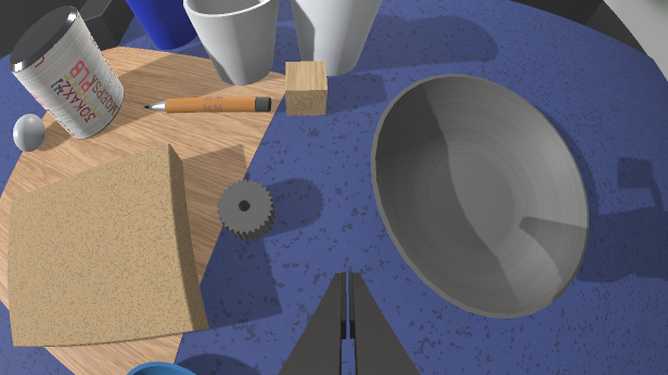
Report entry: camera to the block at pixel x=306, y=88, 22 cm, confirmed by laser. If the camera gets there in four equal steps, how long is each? 5.5 cm
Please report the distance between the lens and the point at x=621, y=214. 24.3 cm
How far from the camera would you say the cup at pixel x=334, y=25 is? 20.6 cm
